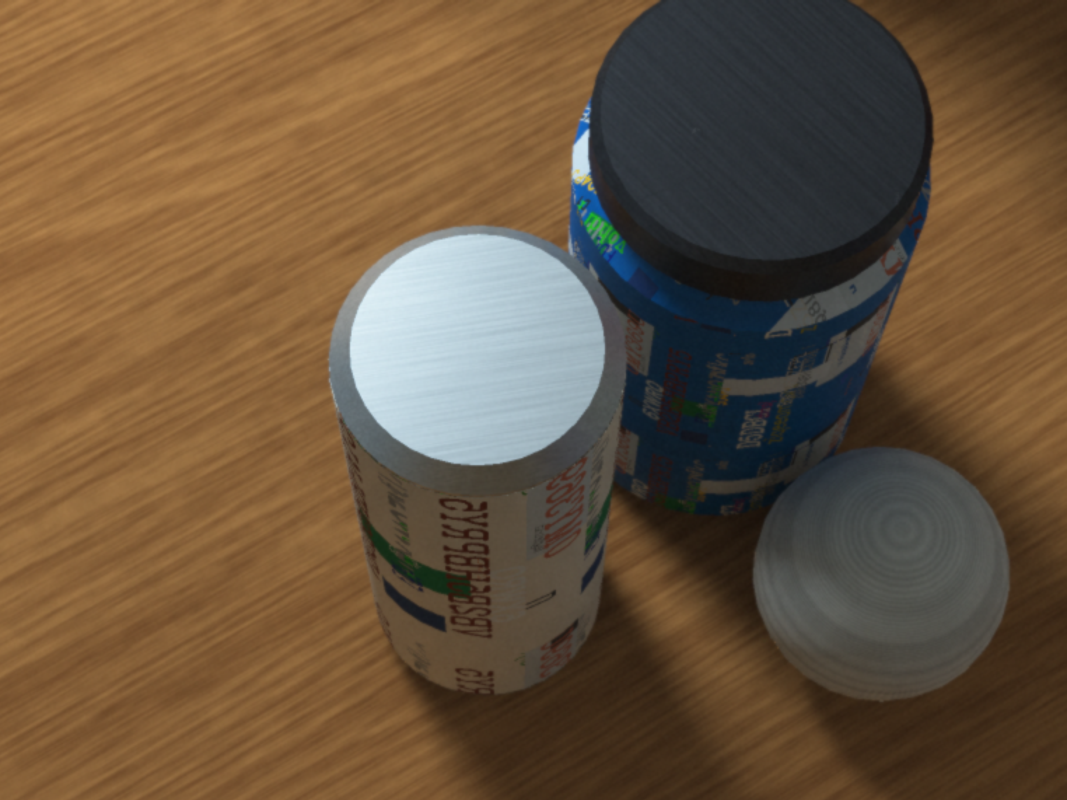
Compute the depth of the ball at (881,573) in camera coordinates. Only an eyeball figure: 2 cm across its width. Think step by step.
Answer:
True span: about 5.5 cm
Edges: (754, 573), (1007, 573)
Apparent span = 1007 - 754 = 253 px
Focal length: about 2060 px
Depth = focal length * true span / apparent span = 2060 * 5.5 / 253 = 44.8 cm
